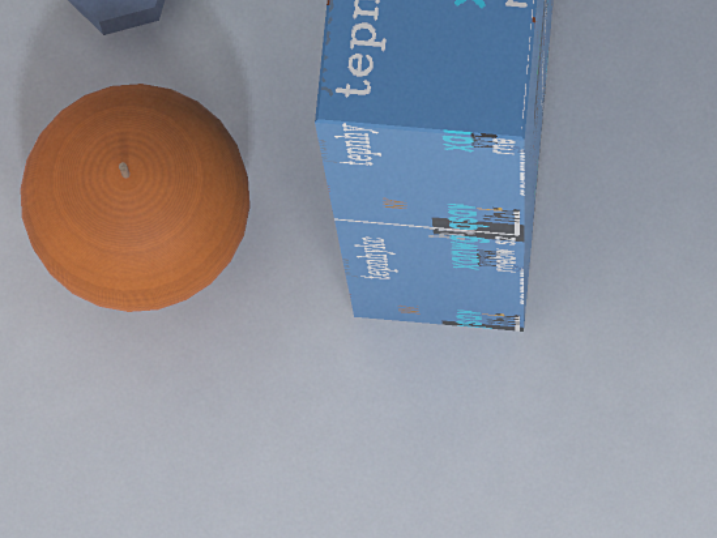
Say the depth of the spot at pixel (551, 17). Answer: 4.5 feet.
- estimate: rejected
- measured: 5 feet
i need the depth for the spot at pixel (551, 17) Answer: 5 feet.
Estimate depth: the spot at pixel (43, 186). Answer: 4.8 feet.
